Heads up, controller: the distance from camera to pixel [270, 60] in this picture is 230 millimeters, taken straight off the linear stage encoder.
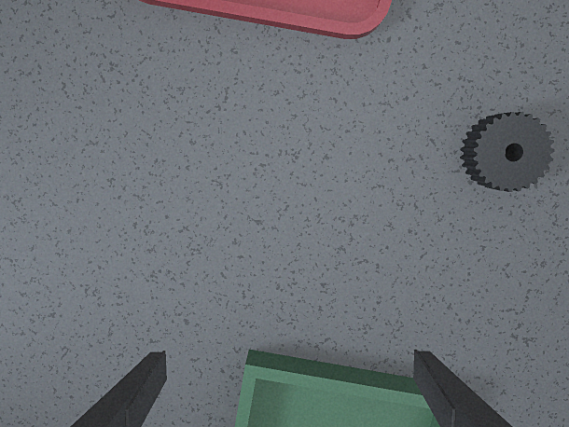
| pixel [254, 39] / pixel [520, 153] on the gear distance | 151 millimeters |
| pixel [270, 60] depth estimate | 230 millimeters |
